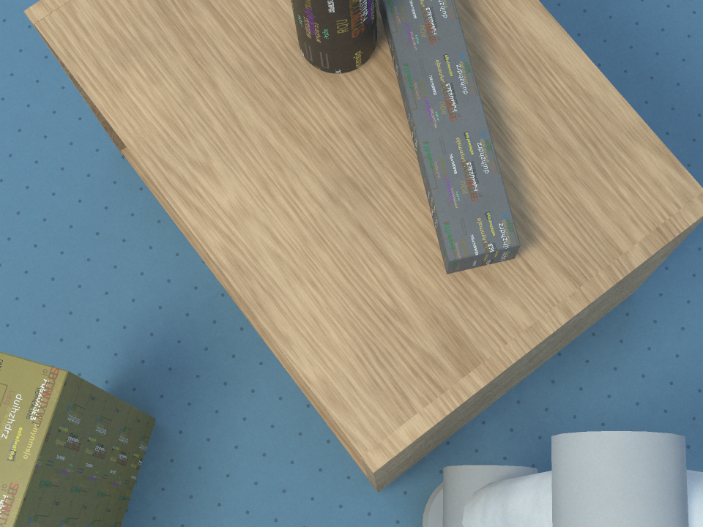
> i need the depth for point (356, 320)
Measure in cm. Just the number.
73.7
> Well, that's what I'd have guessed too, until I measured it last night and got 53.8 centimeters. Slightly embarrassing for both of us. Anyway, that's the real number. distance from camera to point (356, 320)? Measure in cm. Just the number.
53.8
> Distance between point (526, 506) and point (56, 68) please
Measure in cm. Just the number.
48.1
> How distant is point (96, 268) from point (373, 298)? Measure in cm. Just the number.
27.5
